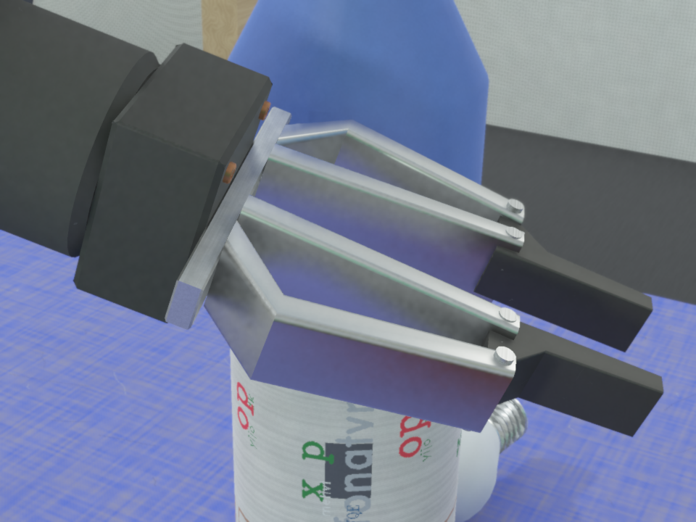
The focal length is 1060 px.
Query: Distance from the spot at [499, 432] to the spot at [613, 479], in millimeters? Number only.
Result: 70
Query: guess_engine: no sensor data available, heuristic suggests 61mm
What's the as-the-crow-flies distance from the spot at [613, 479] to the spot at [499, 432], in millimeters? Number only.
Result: 70
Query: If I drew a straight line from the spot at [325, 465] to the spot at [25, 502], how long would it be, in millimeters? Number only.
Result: 211
